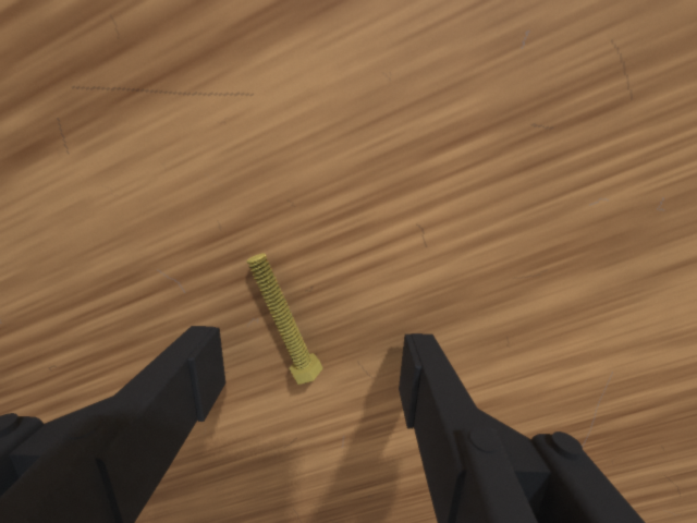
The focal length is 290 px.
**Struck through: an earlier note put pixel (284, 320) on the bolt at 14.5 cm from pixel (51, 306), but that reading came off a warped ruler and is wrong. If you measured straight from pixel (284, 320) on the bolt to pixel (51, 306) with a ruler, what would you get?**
~7.9 cm

